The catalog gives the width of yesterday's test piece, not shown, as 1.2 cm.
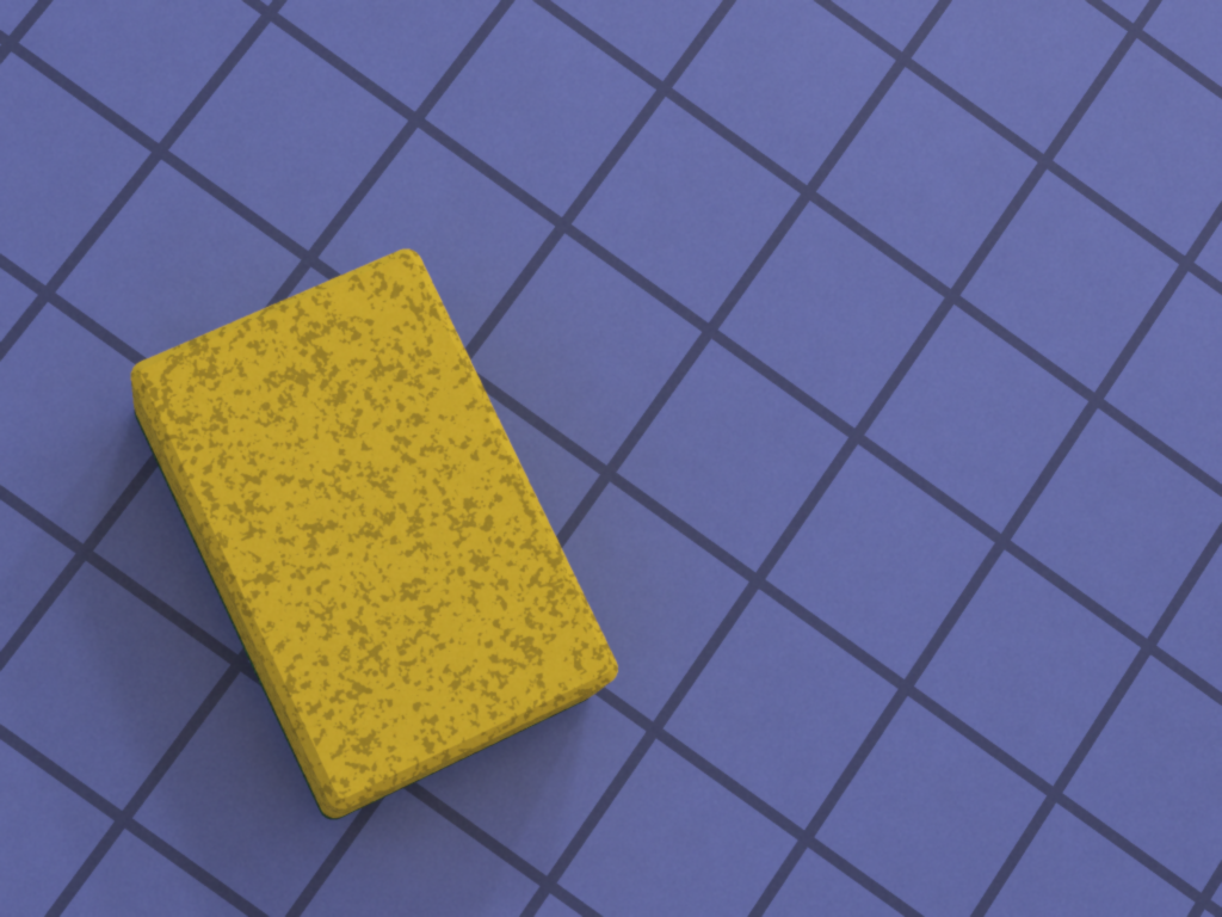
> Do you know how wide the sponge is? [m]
0.068
